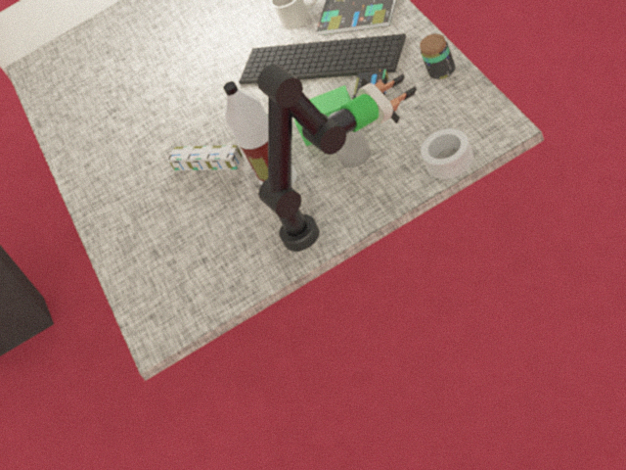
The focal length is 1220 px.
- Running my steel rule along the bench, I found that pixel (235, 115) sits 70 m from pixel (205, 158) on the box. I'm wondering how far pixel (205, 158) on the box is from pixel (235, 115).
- About 0.3 m, going by the photo. Is 70 m a typo?
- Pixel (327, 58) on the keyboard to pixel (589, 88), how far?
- 0.95 m
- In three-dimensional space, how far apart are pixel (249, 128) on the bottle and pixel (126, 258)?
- 0.46 m
